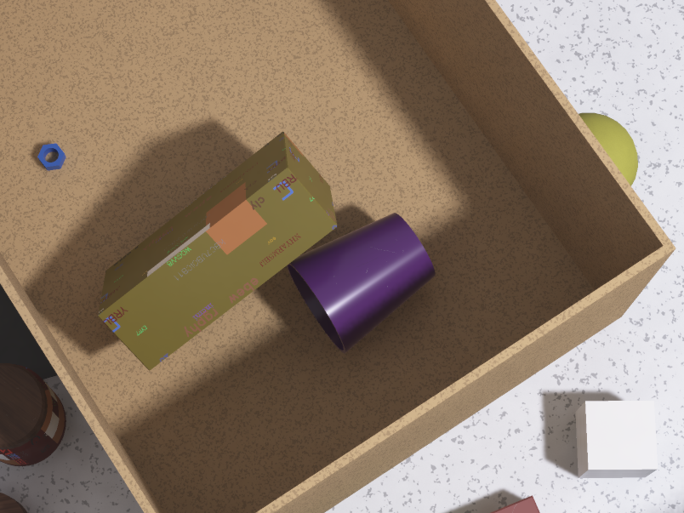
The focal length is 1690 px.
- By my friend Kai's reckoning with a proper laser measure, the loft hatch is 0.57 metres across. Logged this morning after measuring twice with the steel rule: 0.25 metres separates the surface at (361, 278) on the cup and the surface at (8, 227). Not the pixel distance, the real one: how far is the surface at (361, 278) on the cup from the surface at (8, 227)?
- I get 0.25 metres.
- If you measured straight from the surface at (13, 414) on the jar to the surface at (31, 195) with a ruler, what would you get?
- I get 0.18 metres.
